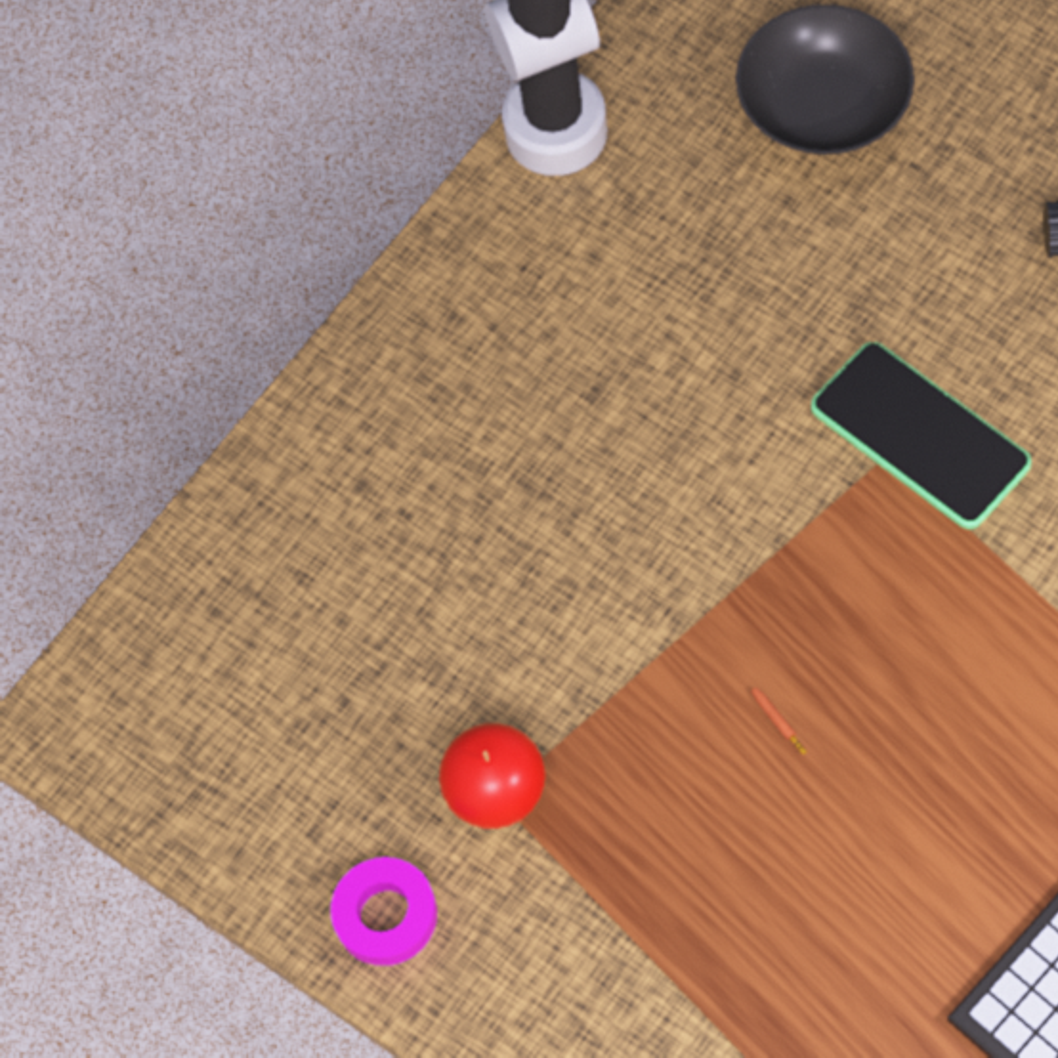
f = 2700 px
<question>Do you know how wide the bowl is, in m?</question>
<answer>I'd say 0.13 meters.</answer>
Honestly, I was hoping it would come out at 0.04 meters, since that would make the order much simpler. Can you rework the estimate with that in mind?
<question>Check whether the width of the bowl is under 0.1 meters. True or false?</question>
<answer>False.</answer>
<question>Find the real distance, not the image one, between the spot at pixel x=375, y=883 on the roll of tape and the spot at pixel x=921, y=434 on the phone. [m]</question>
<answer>0.46 meters</answer>
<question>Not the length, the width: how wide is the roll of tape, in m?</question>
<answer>It measures about 0.06 meters.</answer>
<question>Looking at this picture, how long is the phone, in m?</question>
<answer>I'd say 0.14 meters.</answer>
